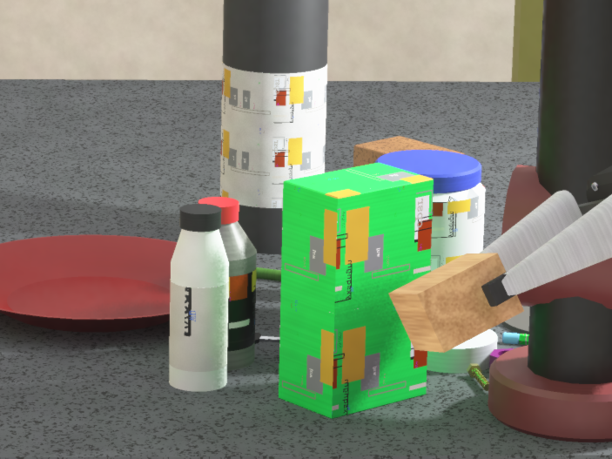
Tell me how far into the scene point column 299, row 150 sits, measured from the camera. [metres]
~2.58 meters
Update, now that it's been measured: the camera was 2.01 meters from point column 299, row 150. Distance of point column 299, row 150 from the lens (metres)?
2.01 meters
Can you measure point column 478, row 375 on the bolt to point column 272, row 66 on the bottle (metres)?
~0.31 meters
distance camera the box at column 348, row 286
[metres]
~1.69 meters
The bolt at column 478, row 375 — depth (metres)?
~1.77 meters
